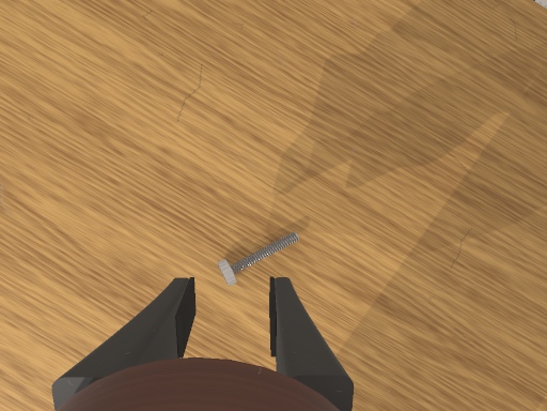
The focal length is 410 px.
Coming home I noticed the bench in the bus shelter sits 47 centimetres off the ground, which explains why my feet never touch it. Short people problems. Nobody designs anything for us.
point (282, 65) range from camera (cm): 22
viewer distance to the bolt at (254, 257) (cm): 19
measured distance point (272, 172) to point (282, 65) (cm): 6
